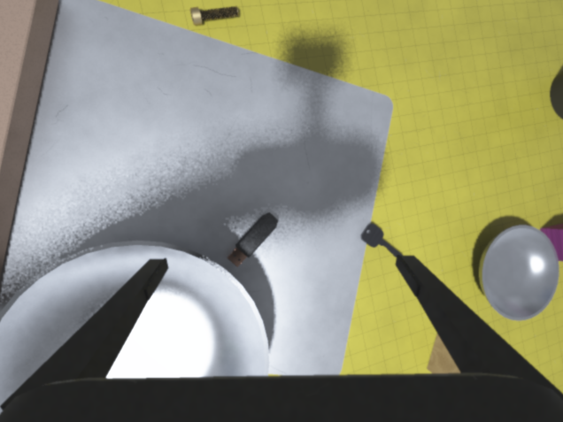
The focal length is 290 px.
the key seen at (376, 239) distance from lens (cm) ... 27.2
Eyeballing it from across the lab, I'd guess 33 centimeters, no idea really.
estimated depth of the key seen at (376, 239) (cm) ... 27.2
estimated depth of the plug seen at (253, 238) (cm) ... 24.2
